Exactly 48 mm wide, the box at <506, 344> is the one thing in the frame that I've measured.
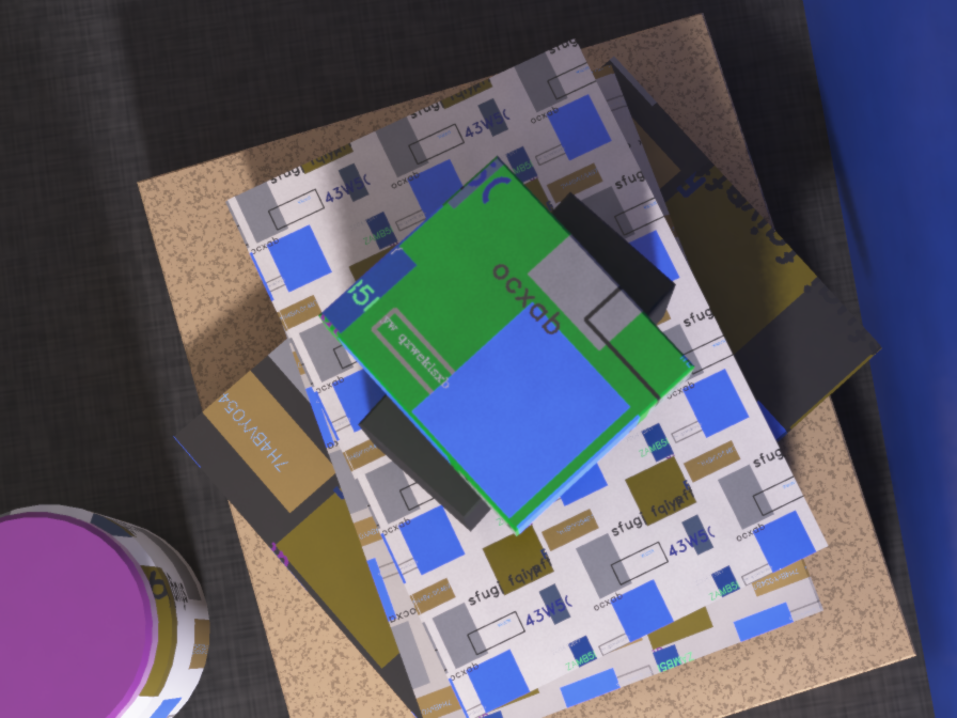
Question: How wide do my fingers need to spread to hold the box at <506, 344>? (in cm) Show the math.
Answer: Real size ≈ 4.8 cm (from the question)
There's nothing to calculate: the width is 4.8 cm.
